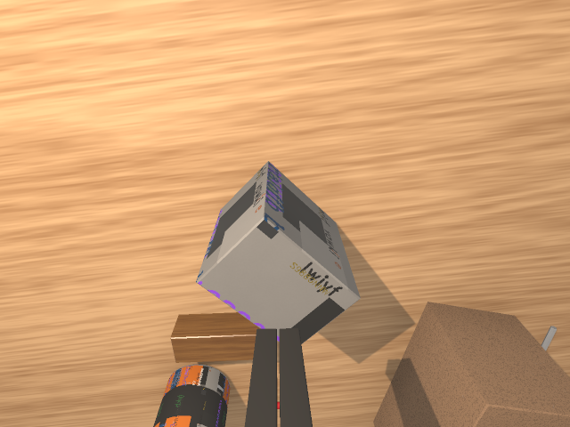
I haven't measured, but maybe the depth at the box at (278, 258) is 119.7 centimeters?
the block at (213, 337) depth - 26.4 centimeters
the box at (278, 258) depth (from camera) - 16.8 centimeters
